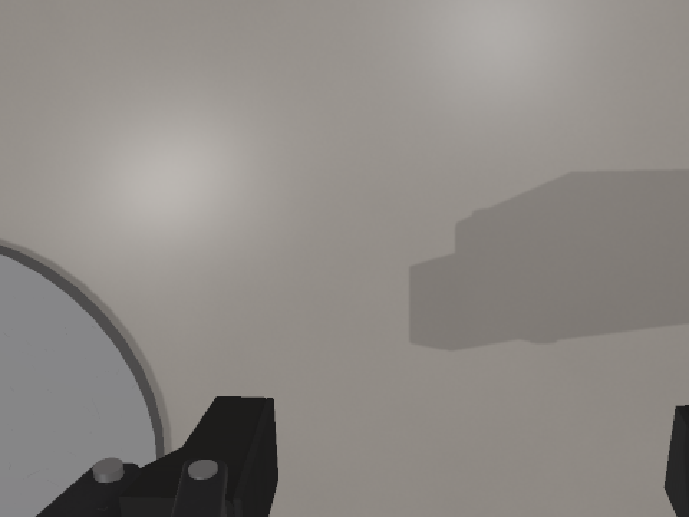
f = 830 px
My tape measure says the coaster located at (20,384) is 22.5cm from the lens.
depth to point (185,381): 21.2cm.
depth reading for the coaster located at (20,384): 22.5cm.
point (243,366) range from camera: 20.5cm.
